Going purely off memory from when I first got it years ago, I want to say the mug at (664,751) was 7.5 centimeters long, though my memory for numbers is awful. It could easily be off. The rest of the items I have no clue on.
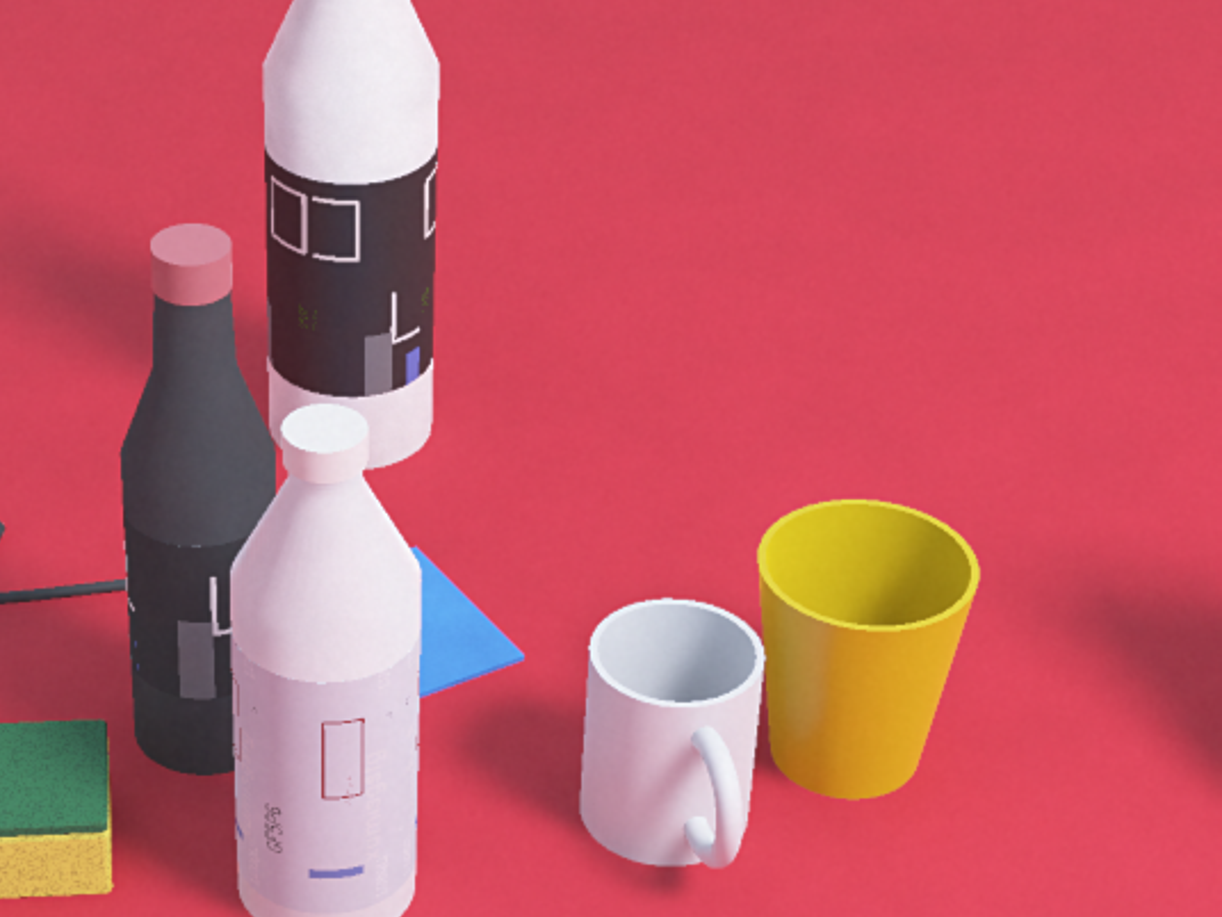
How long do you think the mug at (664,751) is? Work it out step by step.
Depth ~ 122.9 cm
Edge pixels: (663, 865), (679, 601)
Apparent span = sqrt((679 - 663)**2 + (865 - 601)**2) = 264 px
Focal length ~ 3150 px
Actual span = depth * apparent span / focal length = 122.9 * 264 / 3150 = 10.3 cm
